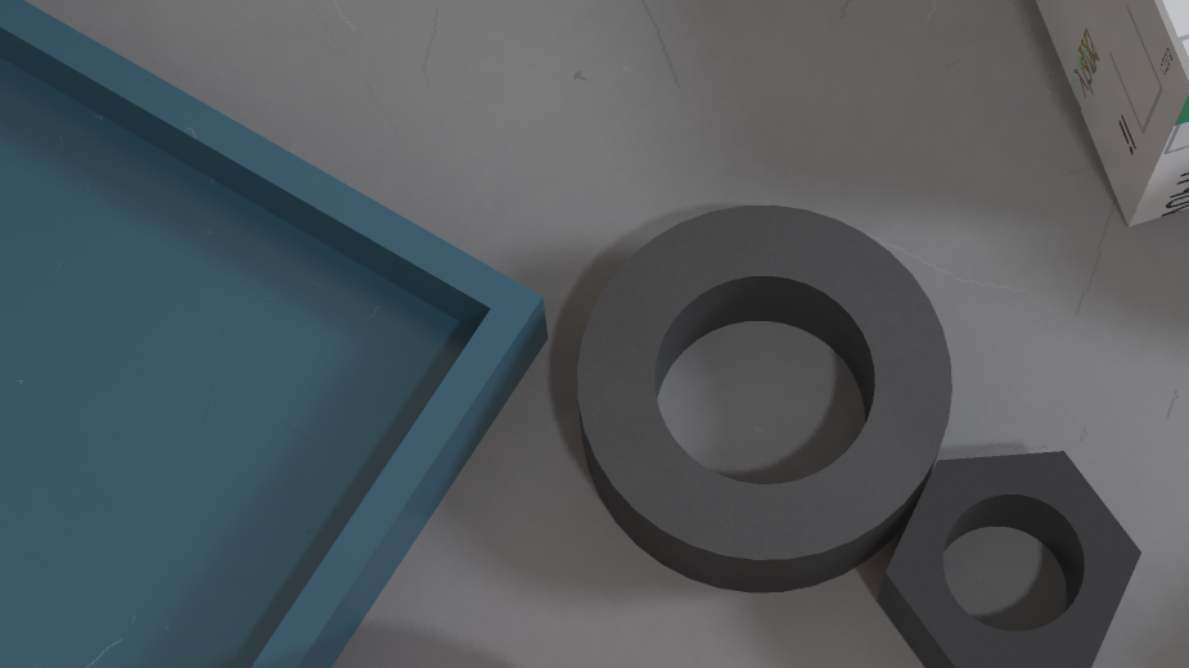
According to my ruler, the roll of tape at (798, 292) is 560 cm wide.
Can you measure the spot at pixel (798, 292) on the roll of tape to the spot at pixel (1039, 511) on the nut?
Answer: 4.8 cm.
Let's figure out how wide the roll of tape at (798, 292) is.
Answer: I think there's been a mix-up: it looks like 5.4 cm, not 560 cm.
